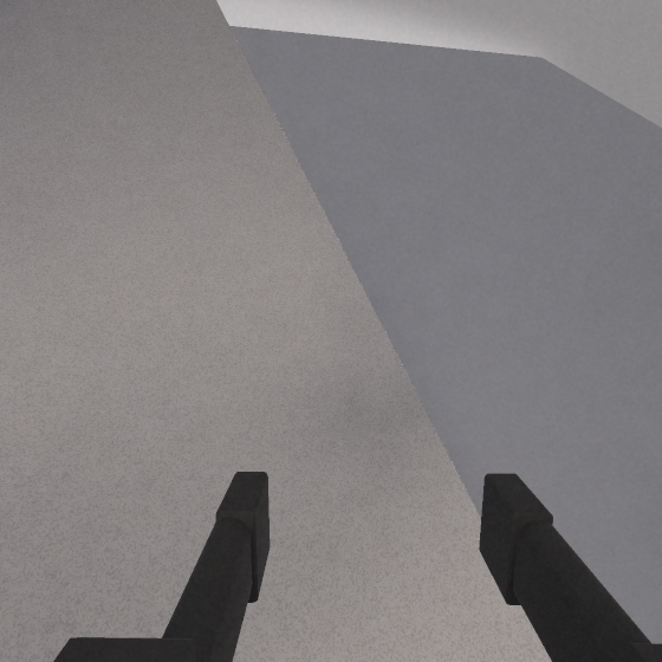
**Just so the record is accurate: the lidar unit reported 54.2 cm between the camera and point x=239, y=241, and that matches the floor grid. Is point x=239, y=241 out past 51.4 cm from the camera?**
Yes.

